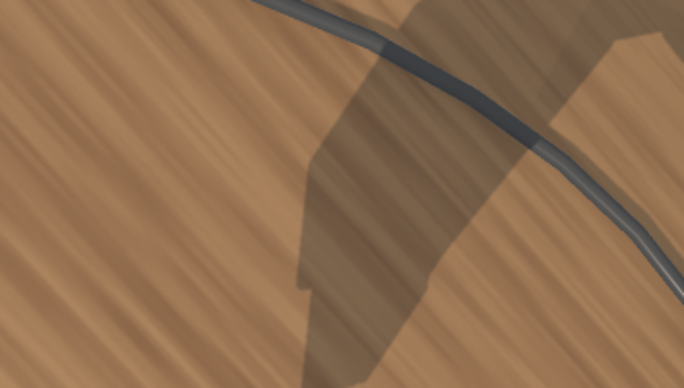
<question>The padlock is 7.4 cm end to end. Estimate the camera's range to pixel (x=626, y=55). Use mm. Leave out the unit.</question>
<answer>244</answer>
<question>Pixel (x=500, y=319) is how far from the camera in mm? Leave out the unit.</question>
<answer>222</answer>
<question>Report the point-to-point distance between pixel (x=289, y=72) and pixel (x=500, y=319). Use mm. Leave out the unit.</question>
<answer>64</answer>
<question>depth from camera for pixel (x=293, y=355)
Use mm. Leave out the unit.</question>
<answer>209</answer>
